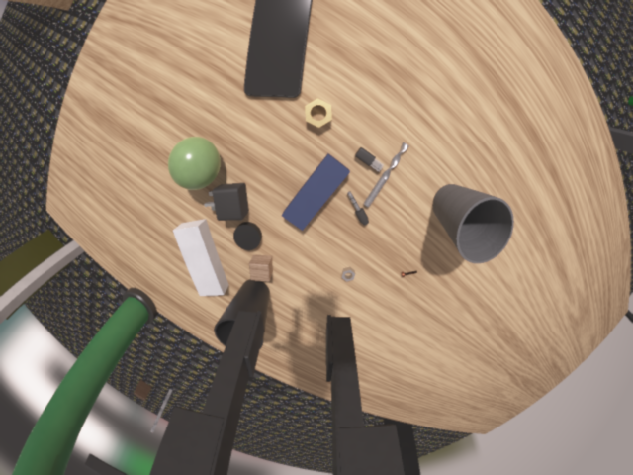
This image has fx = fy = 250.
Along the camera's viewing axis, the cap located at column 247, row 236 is 36 cm out.
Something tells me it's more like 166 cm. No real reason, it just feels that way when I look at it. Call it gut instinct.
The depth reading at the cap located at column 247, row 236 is 36 cm.
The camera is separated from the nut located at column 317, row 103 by 28 cm.
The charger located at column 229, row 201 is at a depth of 32 cm.
